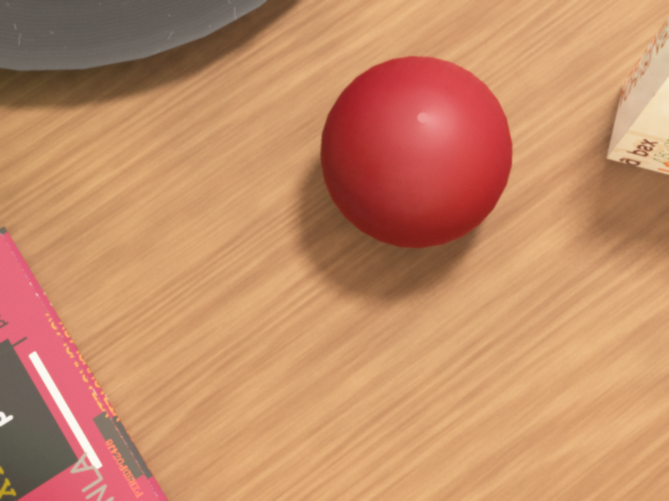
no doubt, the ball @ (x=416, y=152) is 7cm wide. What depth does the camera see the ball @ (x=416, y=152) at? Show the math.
Actual size = 7.0 cm (given)
Edges: (332, 106), (500, 196)
Apparent size = sqrt((500 - 332)**2 + (196 - 106)**2) = 191 px
Focal length ~ 1010 px
Depth = focal length * actual size / apparent size = 1010 * 7.0 / 191 = 37.0 cm
